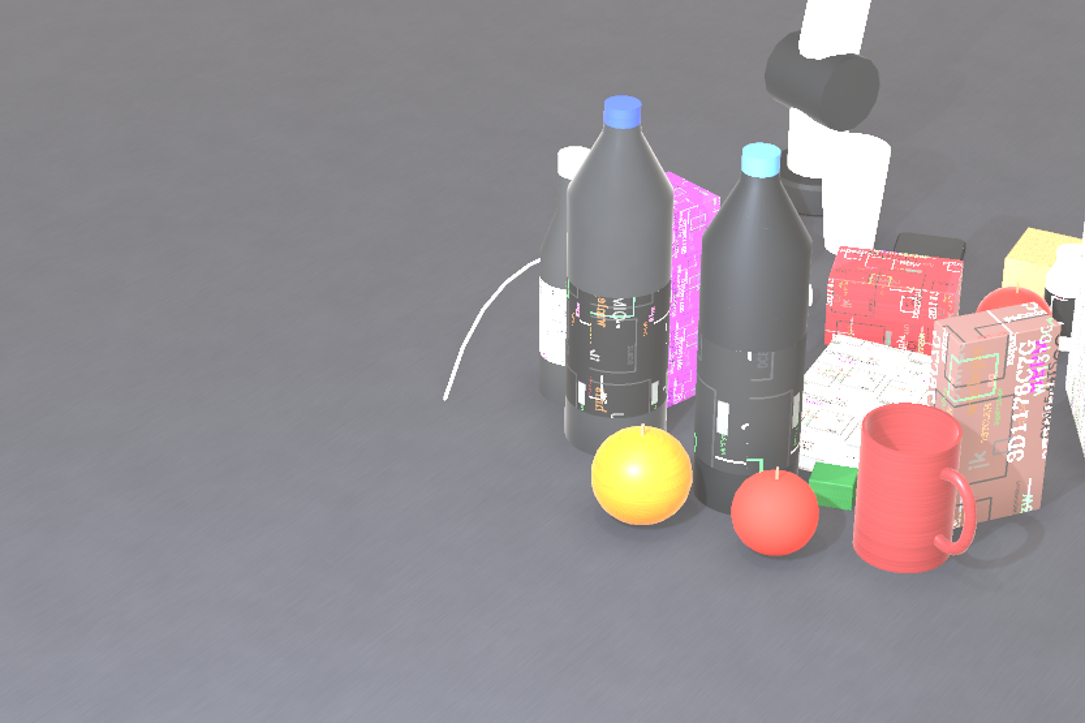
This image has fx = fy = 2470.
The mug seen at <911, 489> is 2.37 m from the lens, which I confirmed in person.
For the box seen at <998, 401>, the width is 0.12 m.
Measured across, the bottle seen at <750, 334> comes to 0.11 m.
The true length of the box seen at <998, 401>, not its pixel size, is 0.22 m.
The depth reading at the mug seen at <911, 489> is 2.37 m.
